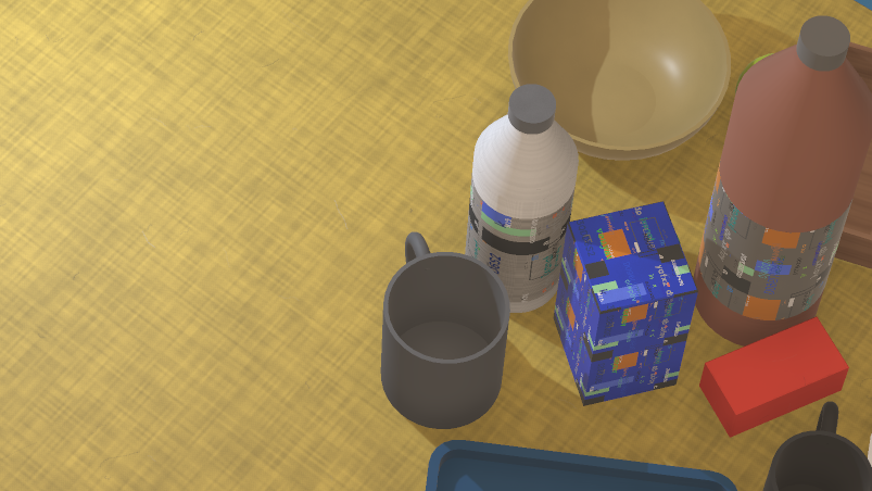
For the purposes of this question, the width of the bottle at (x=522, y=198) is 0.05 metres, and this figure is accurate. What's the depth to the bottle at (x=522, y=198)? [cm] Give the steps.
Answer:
True size = 5.0 cm, as given
Edges: (471, 191), (571, 204)
Size in the image = sqrt((571 - 471)^2 + (204 - 191)^2) = 101 px
Focal length: about 2550 px
Depth = focal length * true size / size in the image = 2550 * 5.0 / 101 = 126.2 cm
